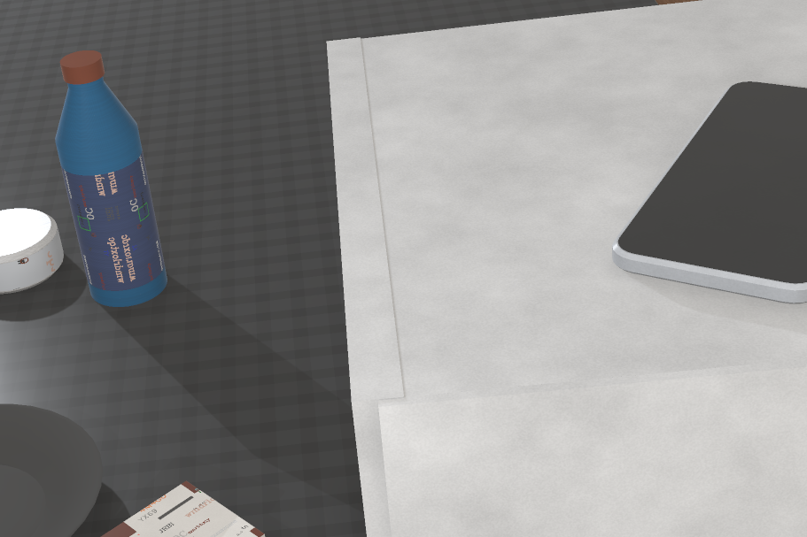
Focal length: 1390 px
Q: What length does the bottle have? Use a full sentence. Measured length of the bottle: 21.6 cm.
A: The overall length of the bottle works out to 21.6 cm.
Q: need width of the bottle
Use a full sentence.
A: The true width of the bottle is 6.5 cm.
